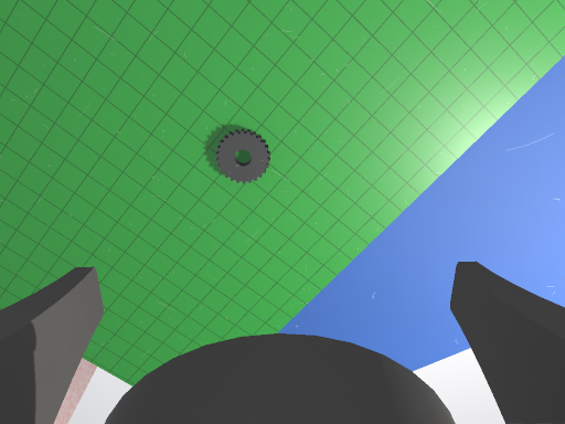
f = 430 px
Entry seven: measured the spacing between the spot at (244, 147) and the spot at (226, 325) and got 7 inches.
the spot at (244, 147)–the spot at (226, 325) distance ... 7 inches
